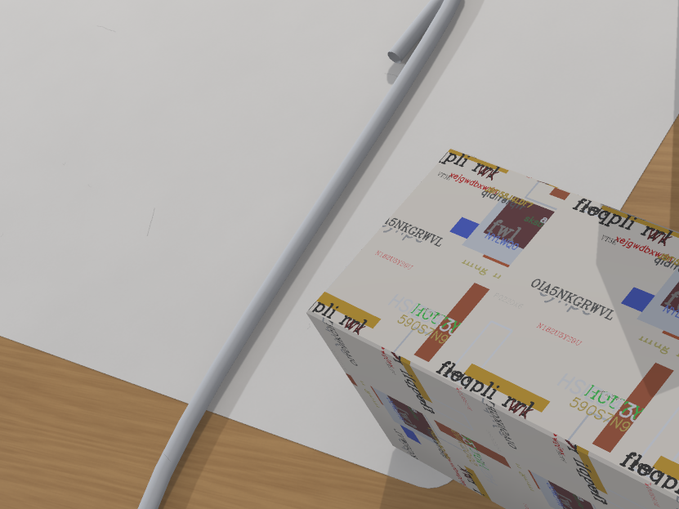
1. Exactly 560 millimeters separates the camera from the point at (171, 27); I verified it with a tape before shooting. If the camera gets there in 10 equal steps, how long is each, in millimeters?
56 millimeters
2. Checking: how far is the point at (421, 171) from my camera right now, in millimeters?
~464 millimeters
